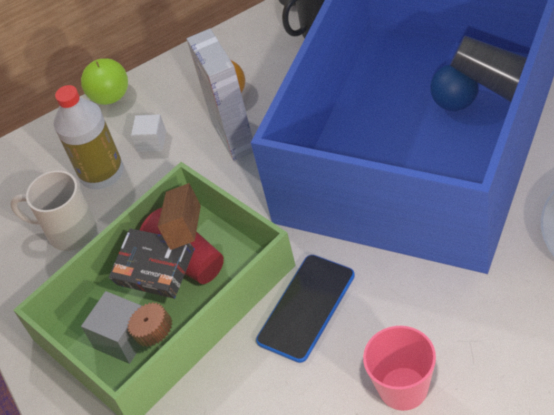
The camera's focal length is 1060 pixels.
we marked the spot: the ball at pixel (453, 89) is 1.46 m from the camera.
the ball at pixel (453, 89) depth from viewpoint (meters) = 1.46
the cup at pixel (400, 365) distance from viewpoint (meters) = 1.27
